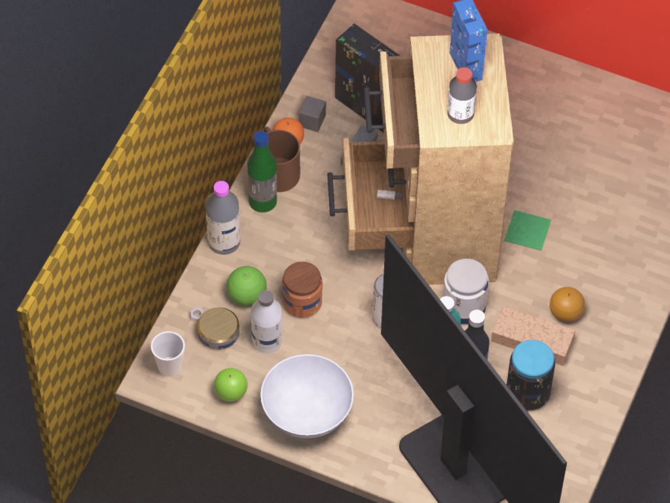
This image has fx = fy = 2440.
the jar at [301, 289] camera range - 4.9 meters
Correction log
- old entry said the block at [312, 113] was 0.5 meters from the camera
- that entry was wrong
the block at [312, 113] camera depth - 5.2 meters
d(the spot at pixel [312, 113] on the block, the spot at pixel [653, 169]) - 0.7 meters
